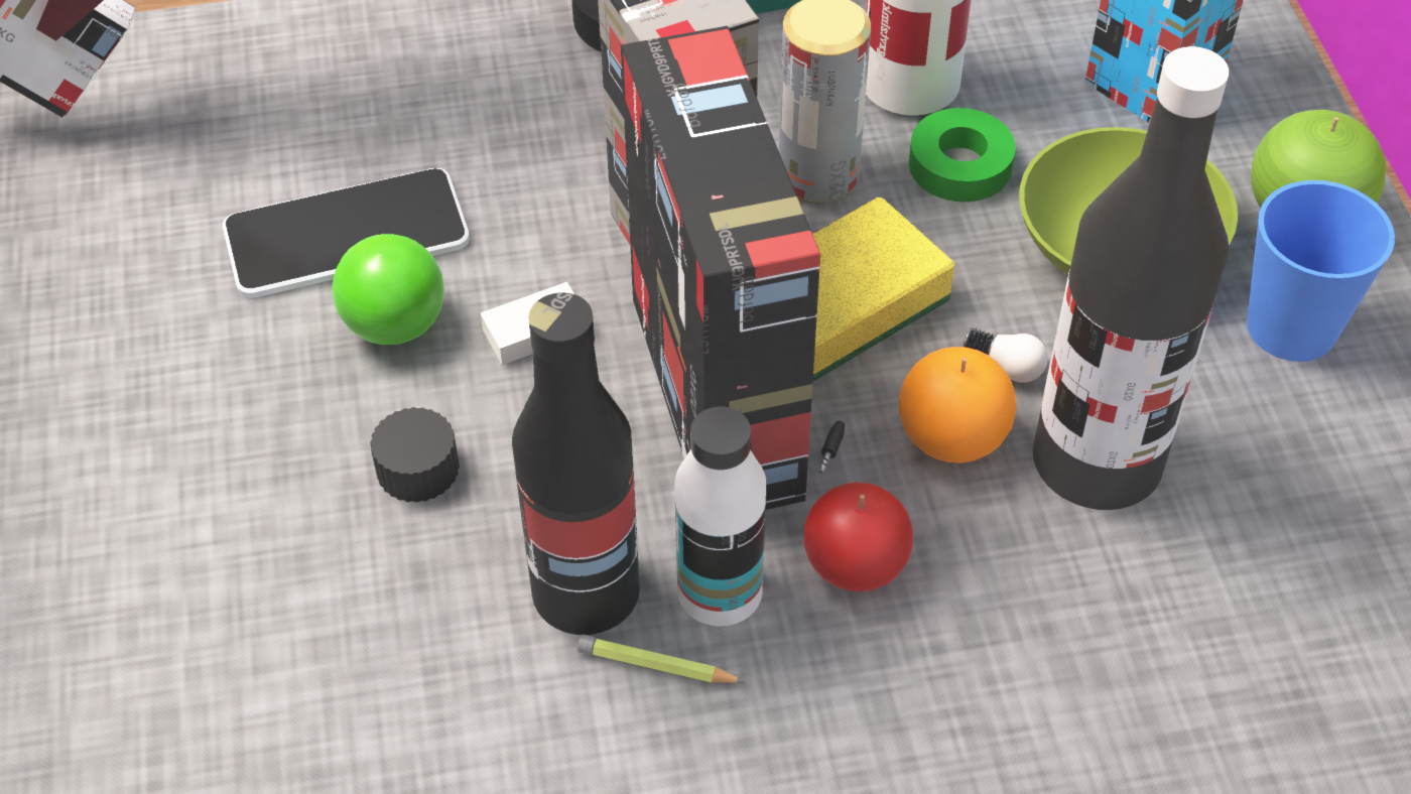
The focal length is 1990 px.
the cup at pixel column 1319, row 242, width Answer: 71 millimetres.
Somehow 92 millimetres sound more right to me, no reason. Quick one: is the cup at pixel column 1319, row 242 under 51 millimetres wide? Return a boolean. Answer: False
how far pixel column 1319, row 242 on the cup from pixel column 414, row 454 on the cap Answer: 555 millimetres.
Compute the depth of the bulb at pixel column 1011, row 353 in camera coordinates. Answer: 1177 millimetres.
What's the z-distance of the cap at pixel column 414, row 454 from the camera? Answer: 1129 millimetres.
